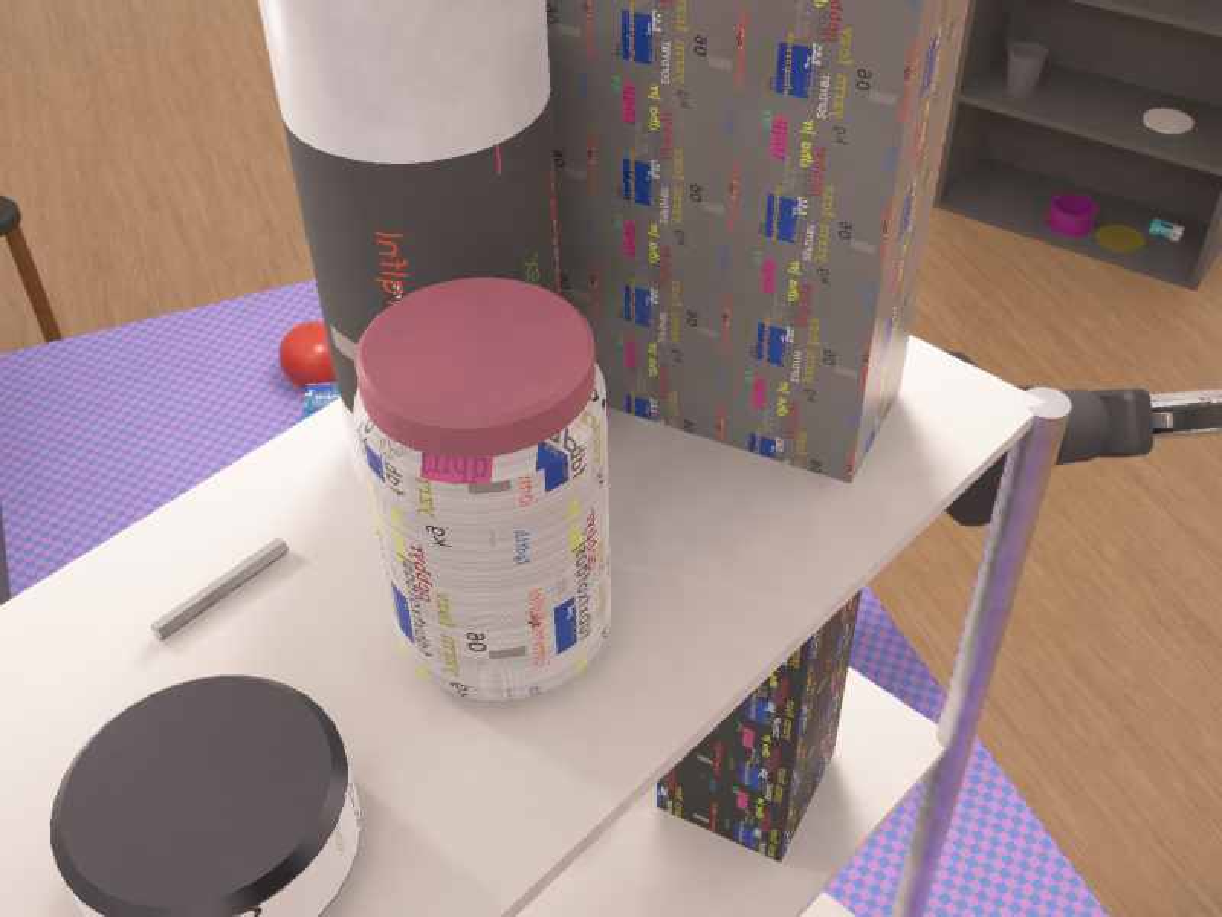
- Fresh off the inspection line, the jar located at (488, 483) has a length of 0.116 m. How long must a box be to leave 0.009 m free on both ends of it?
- 0.134 m
